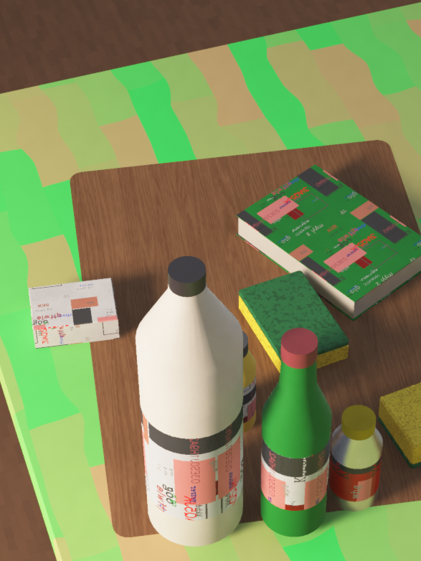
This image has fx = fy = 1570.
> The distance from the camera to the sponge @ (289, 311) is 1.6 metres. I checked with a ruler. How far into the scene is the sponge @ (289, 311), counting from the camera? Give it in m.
1.6 metres
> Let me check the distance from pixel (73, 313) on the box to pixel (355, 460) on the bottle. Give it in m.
0.36 metres
